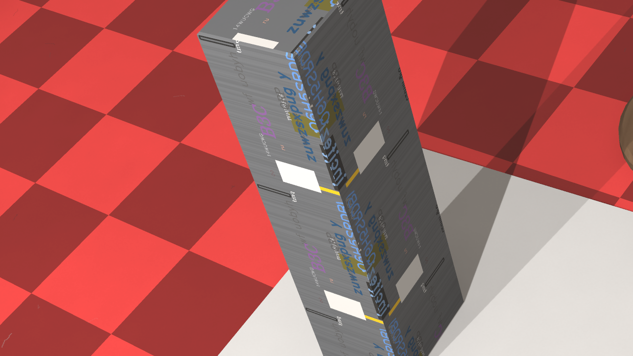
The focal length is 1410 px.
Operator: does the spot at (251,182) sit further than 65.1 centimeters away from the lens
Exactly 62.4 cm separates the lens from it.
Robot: No
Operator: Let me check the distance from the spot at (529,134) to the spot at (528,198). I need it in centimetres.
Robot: Straight line: 3.9 centimeters.
